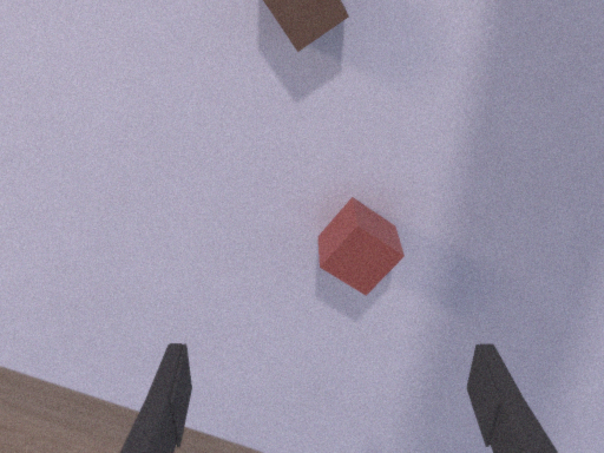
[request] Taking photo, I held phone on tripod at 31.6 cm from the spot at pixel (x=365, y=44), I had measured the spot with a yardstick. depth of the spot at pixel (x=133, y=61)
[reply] 32 cm
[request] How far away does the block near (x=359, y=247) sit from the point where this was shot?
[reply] 33.9 cm
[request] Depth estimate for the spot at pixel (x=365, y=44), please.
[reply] 31.6 cm
